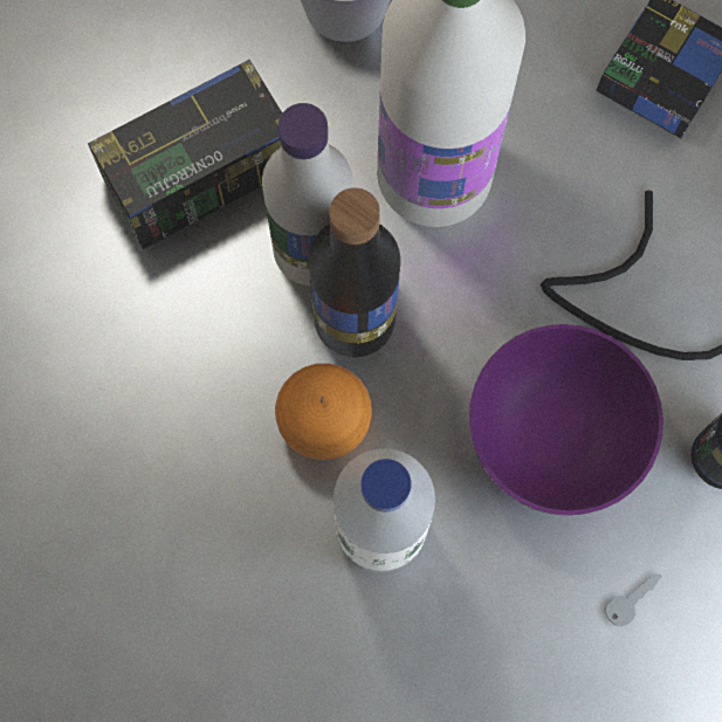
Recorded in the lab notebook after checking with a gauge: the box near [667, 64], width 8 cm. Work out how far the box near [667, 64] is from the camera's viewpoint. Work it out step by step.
Actual size = 8.0 cm (your figure)
Endpoints: (624, 39), (711, 88)
Apparent size = sqrt((711 - 624)^2 + (88 - 39)^2) = 100 px
Focal length ≈ 1520 px
Distance = focal length * actual size / apparent size = 1520 * 8.0 / 100 = 121.6 cm
